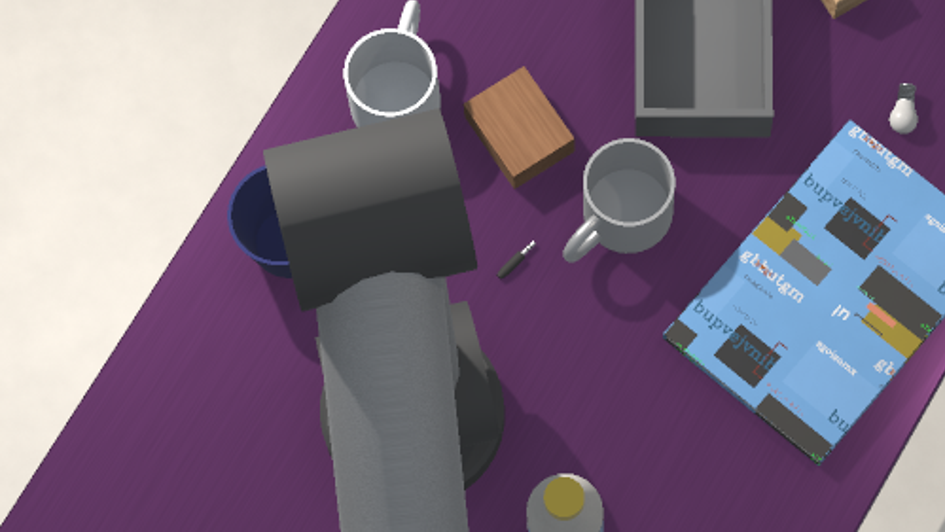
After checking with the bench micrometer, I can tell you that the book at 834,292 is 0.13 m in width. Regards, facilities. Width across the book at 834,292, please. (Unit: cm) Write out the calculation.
Actual span = 13.0 cm (from the question)
So the width is 13.0 cm.
